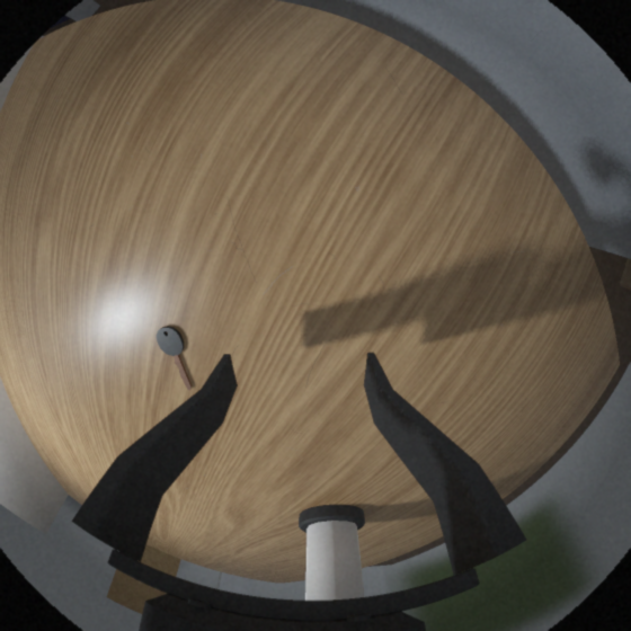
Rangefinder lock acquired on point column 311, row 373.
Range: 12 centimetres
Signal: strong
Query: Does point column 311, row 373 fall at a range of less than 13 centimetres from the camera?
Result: Yes
